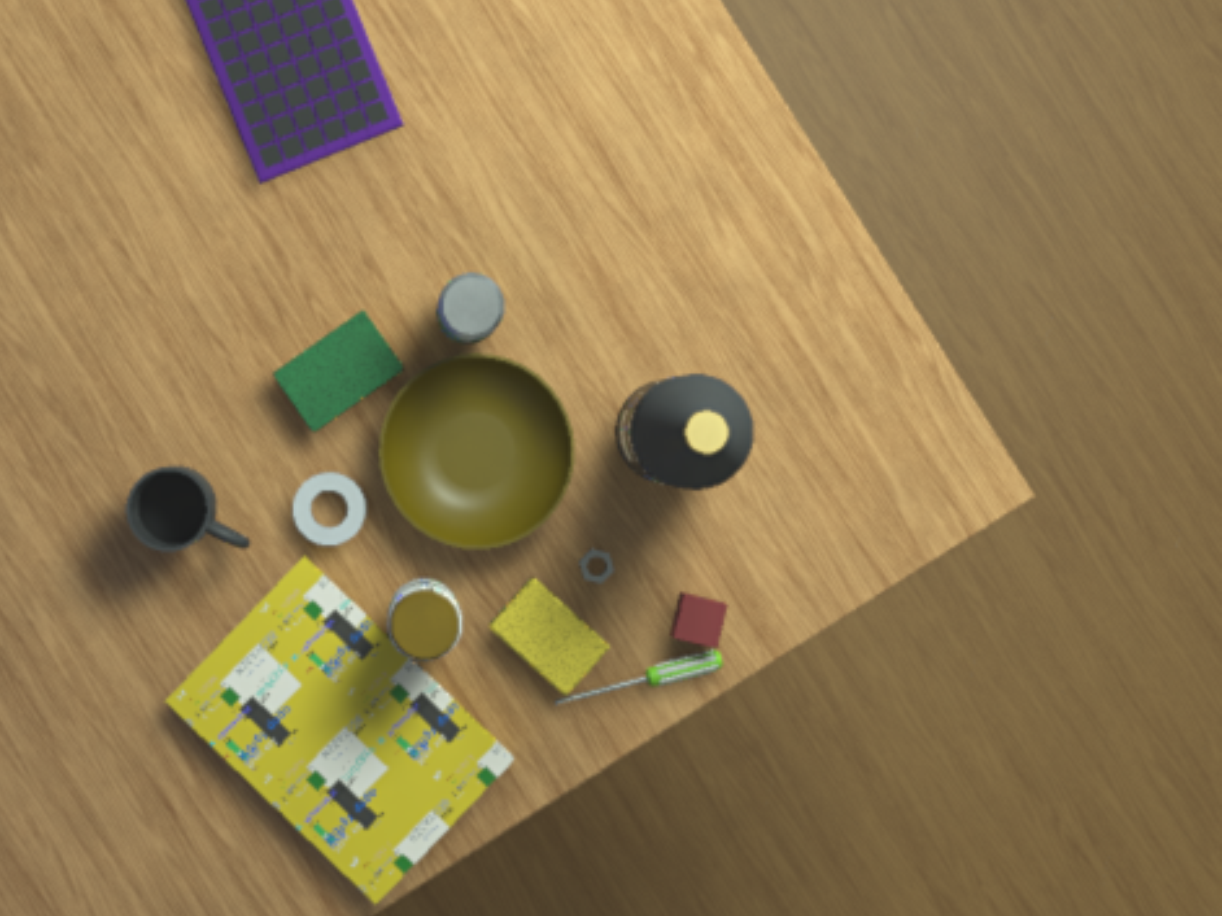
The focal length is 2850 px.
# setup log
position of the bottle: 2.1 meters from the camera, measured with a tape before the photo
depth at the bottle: 2.1 meters
